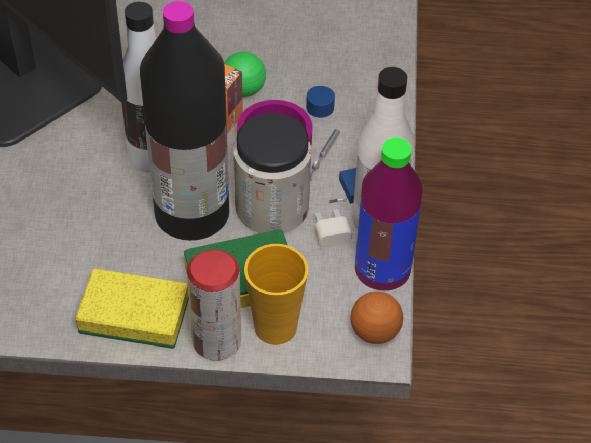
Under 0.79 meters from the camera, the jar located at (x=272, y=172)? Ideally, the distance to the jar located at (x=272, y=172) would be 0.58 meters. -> No
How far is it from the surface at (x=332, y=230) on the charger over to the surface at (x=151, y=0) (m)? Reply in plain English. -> Around 0.48 meters.
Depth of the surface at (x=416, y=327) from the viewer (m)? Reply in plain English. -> I'd say 2.2 meters.
